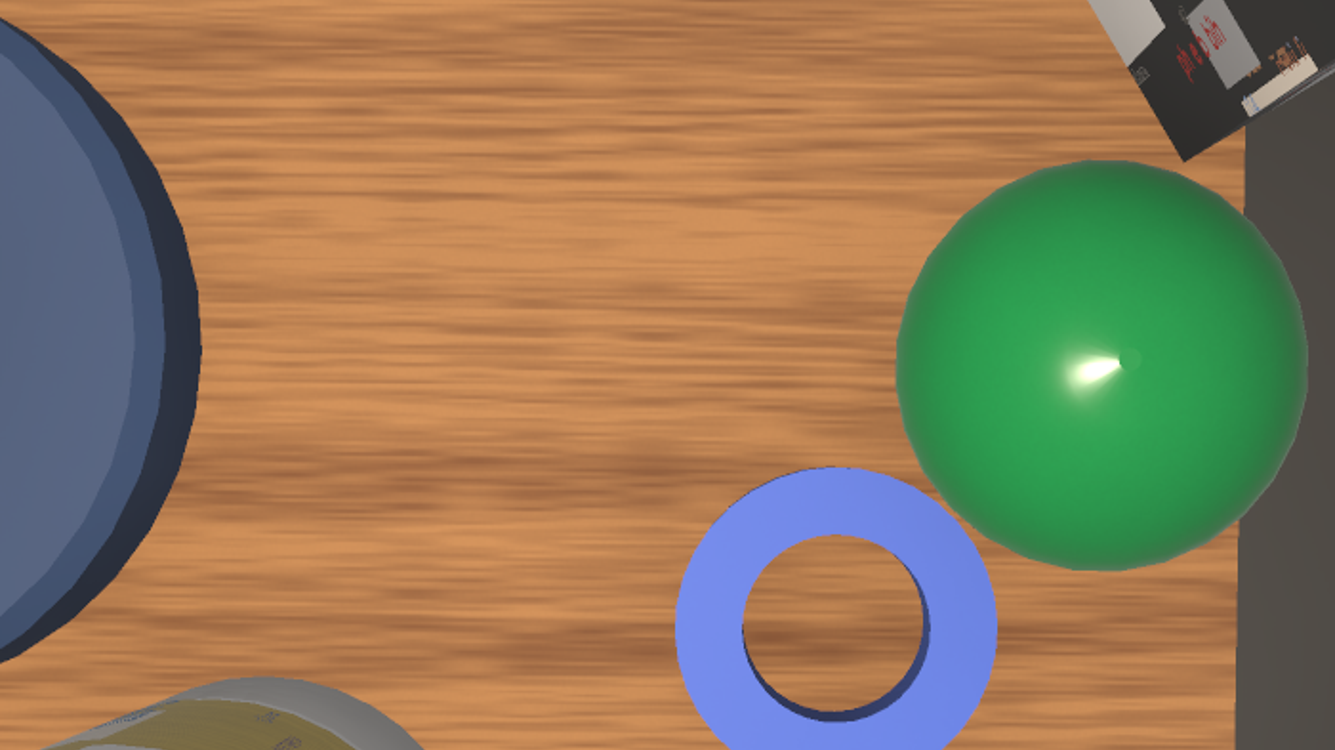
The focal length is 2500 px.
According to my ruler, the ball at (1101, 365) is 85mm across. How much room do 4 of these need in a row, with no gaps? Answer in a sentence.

Going by the figure you gave, it's 340mm.

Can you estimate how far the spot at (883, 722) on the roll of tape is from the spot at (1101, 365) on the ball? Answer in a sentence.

Between the spot at (1101, 365) on the ball and the spot at (883, 722) on the roll of tape, the distance is 108mm.

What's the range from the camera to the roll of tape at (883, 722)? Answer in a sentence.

Seen from the camera, the roll of tape at (883, 722) lies at a depth of 561mm.

